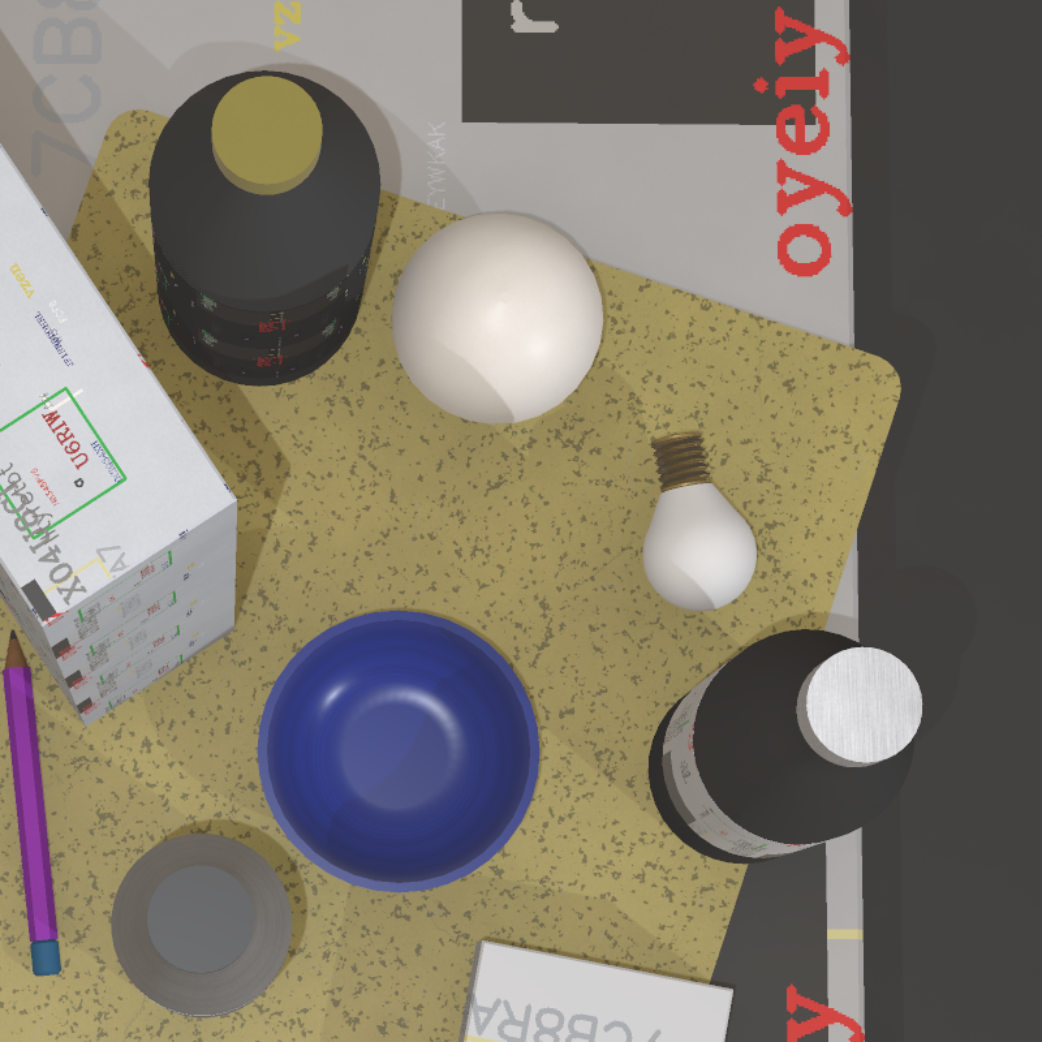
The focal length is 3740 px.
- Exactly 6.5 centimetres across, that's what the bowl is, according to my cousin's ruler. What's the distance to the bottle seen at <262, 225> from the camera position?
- 77.2 centimetres
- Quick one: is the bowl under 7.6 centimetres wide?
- Yes
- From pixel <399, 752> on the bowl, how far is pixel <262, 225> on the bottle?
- 16.4 centimetres
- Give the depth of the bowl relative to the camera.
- 88.3 centimetres
